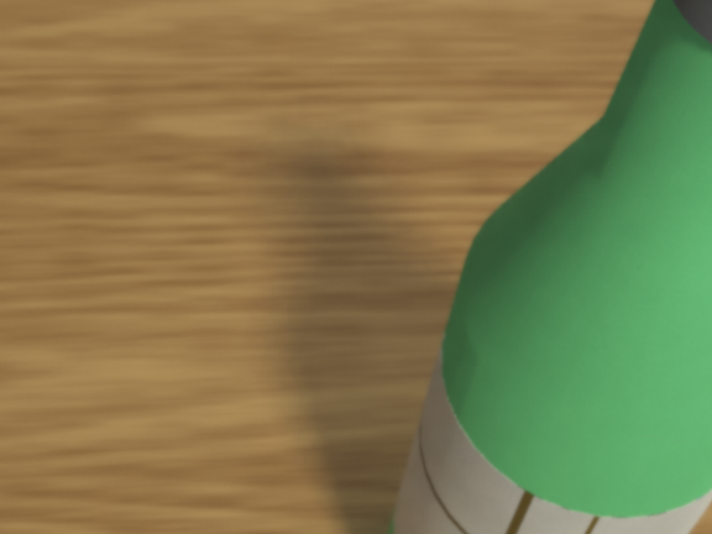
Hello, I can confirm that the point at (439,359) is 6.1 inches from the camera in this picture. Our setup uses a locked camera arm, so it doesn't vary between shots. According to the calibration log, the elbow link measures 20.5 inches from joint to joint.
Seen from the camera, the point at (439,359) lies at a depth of 6.1 inches.
